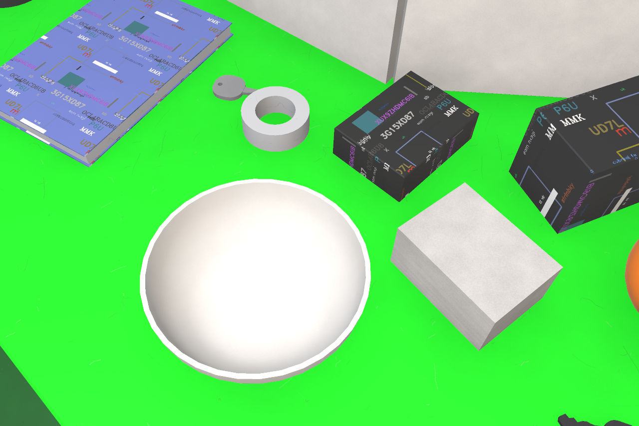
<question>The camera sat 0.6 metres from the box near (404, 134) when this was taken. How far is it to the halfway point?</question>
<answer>0.3 metres.</answer>
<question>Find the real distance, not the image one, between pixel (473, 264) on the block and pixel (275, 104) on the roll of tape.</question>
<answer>Around 0.282 metres.</answer>
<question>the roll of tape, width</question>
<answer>Around 0.069 metres.</answer>
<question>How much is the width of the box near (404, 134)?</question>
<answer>Around 0.125 metres.</answer>
